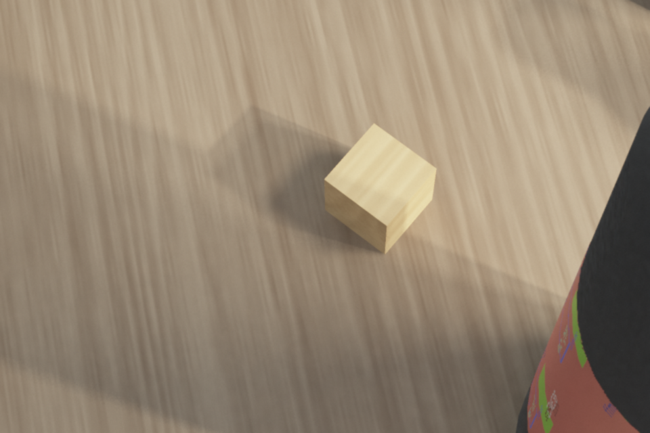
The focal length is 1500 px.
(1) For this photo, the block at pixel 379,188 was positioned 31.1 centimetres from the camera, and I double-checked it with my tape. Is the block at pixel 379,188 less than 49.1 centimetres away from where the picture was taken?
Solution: Yes
